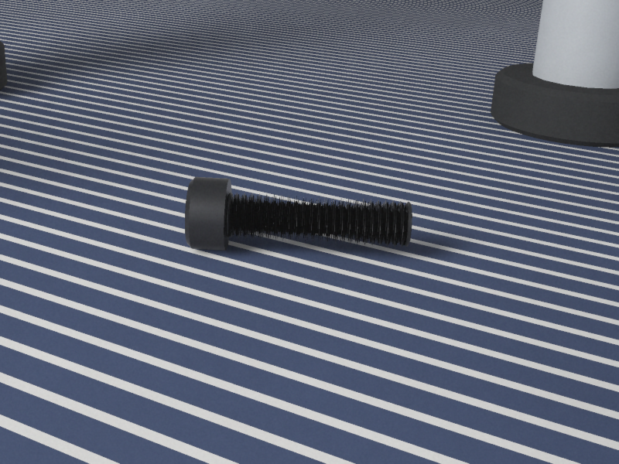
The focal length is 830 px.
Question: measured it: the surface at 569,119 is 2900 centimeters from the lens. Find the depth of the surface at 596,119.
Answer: 54.2 centimeters

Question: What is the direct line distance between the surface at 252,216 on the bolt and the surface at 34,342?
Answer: 10.8 centimeters

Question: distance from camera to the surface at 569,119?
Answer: 2900 centimeters can't be right. It looks like about 54.6 centimeters.

